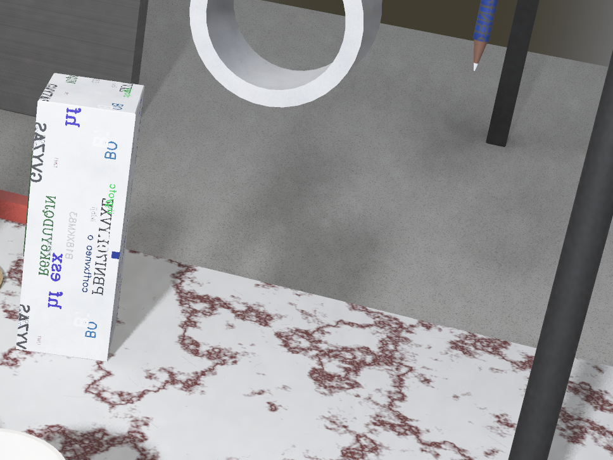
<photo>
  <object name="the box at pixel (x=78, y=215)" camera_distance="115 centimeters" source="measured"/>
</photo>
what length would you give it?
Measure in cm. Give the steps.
Distance = 115.0 cm (your figure)
Opposite edges: (60, 354), (93, 78)
Apparent size = √((93 - 60)² + (354 - 78)²) = 278 px
Focal length ≈ 1250 px
Physical size = distance · apparent size / focal length = 115.0 · 278 / 1250 = 25.6 cm
